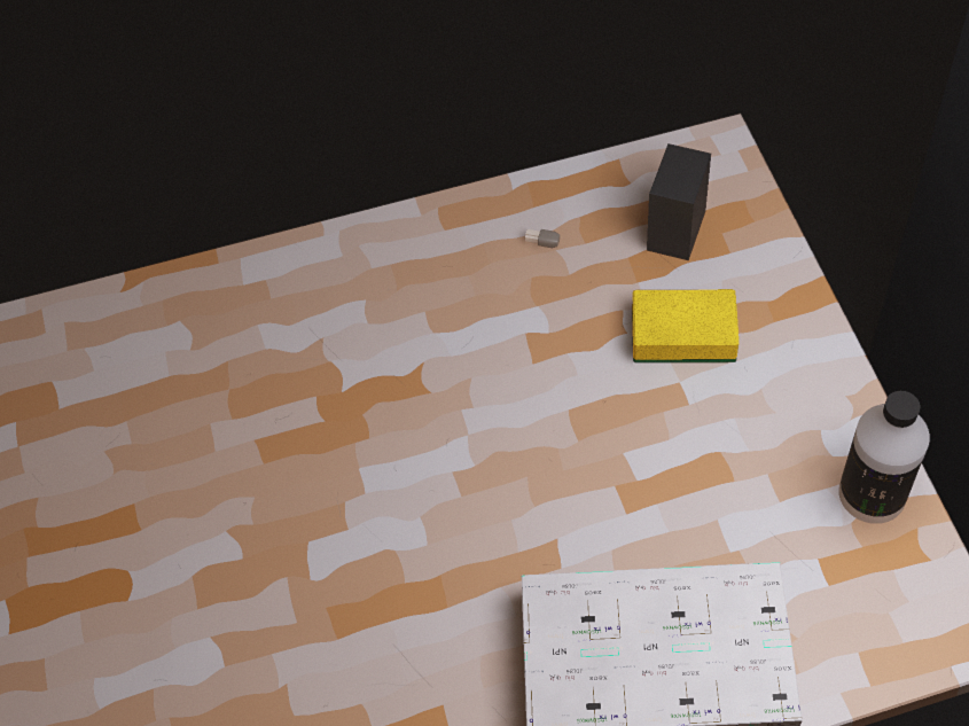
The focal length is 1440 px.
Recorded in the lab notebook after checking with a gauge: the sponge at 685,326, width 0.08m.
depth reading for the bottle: 1.35m
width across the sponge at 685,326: 0.08m
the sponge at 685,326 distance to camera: 1.54m
